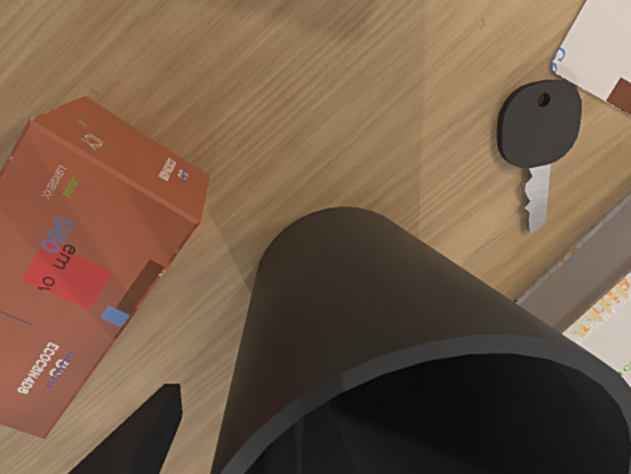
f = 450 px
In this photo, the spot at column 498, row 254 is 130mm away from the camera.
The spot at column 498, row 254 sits 130mm from the camera.
